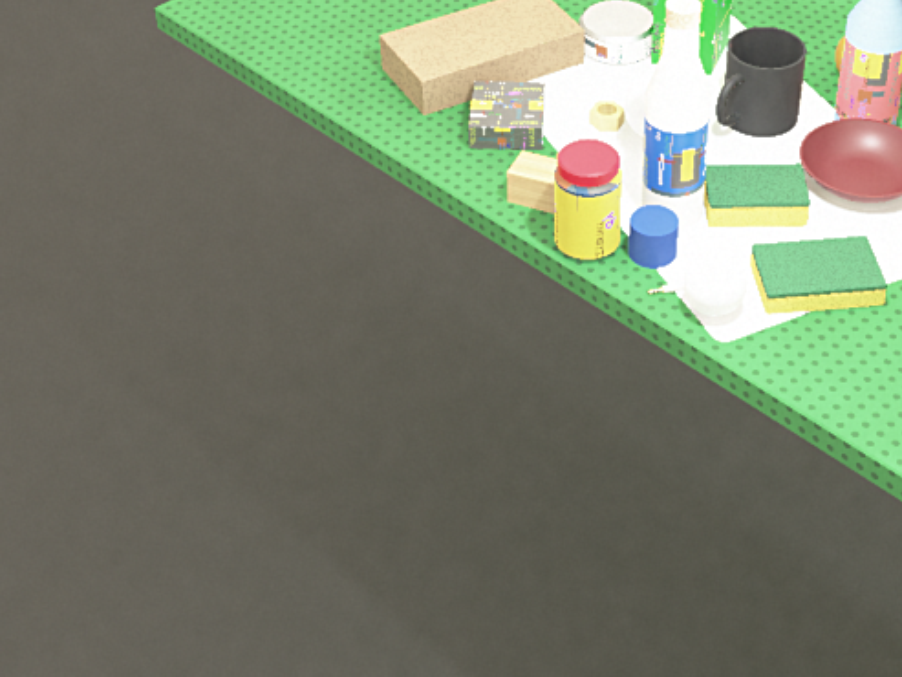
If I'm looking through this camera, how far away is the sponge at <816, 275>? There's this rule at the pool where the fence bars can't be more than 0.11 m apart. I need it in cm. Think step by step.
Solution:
Physical span ≈ 11.5 cm
Endpoints: (755, 279), (881, 269)
Span in pixels = sqrt((881 - 755)^2 + (279 - 269)^2) = 126 px
Focal length ≈ 1580 px
Distance = focal length * physical span / span in pixels = 1580 * 11.5 / 126 = 144.2 cm
